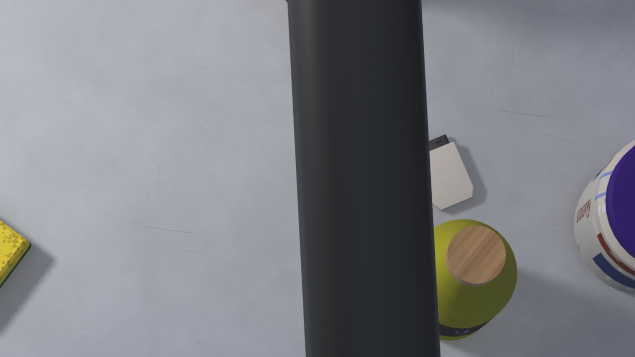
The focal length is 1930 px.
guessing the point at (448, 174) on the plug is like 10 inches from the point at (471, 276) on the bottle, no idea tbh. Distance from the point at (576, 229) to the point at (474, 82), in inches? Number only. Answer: 4.5
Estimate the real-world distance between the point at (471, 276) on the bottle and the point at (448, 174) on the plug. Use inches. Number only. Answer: 9.4
